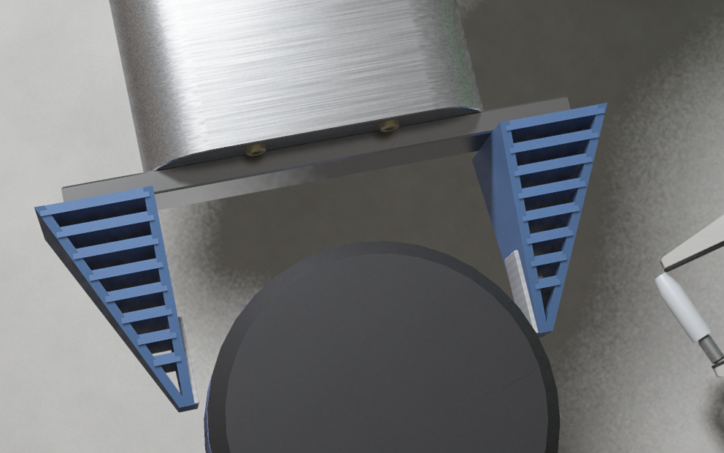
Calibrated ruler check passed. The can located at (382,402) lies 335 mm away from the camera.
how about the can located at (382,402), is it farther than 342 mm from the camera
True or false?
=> false
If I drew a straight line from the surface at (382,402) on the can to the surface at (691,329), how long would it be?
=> around 239 mm
